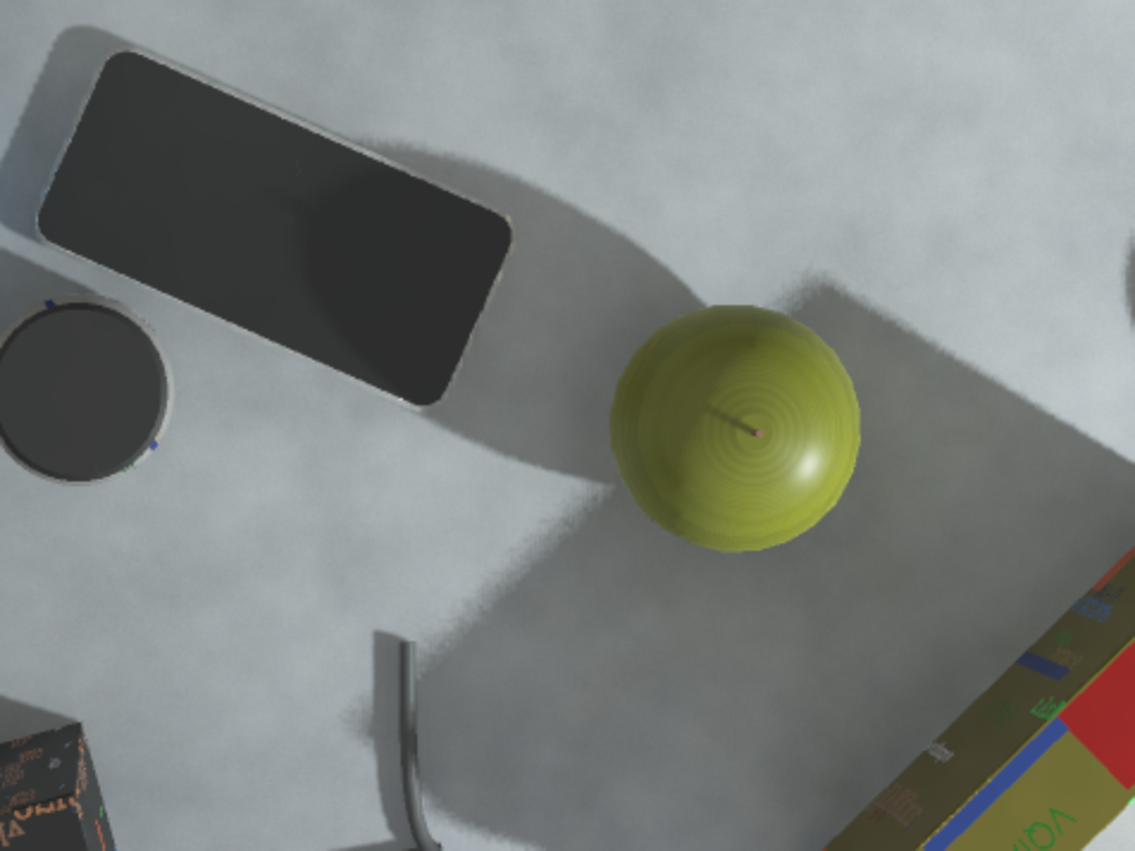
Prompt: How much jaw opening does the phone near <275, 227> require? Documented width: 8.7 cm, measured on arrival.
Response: 8.7 cm

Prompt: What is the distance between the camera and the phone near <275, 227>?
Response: 143.3 cm

